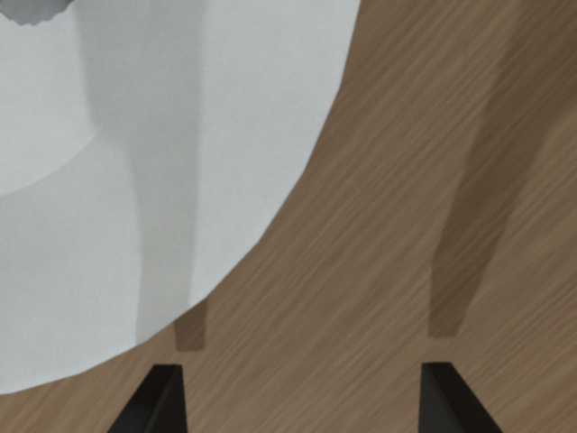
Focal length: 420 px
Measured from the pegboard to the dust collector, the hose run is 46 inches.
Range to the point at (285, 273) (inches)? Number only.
4.5
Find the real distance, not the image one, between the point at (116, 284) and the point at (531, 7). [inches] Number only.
4.6
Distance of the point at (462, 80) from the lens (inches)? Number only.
4
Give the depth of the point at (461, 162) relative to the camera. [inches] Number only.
4.2
